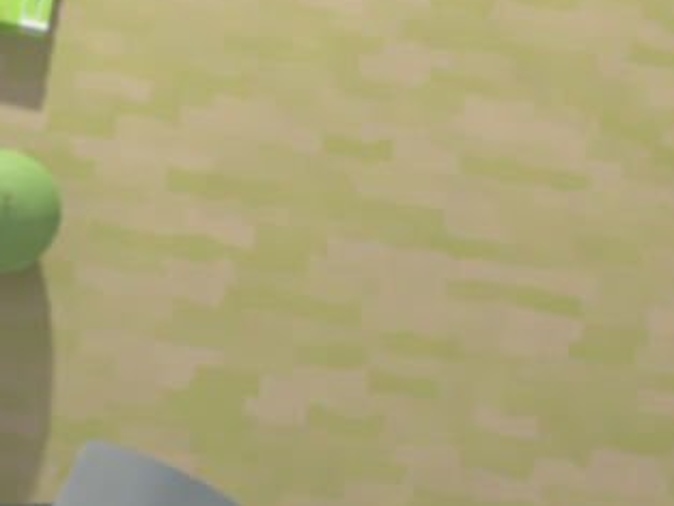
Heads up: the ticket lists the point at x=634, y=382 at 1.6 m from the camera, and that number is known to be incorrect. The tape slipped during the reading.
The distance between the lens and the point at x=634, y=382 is 1.7 m.
